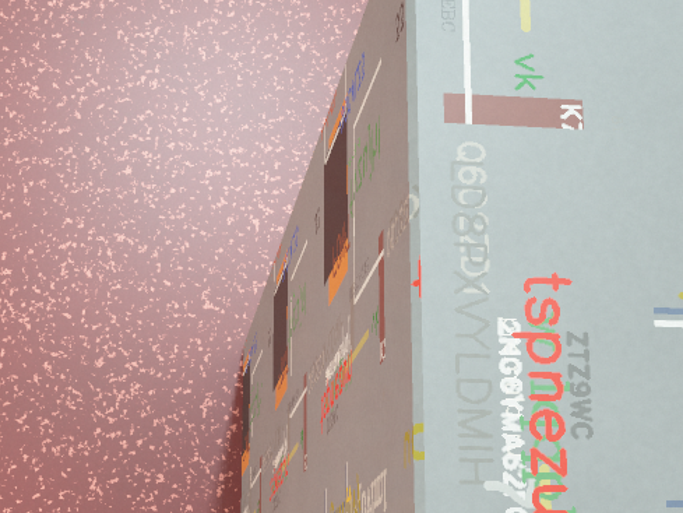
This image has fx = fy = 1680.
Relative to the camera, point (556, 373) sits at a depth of 15 centimeters.
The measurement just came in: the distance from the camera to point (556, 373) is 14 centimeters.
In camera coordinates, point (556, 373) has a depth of 14 centimeters.
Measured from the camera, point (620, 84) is 14.9 centimeters away.
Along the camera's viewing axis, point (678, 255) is 14.5 centimeters out.
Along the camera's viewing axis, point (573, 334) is 14.1 centimeters out.
